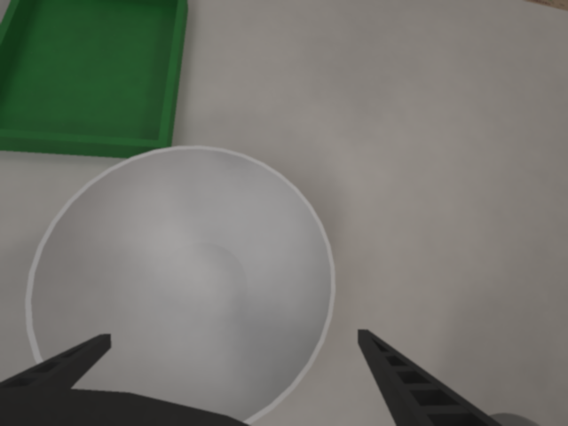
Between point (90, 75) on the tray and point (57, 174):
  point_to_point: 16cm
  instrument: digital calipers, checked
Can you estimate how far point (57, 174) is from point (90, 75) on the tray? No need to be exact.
It's 16cm.
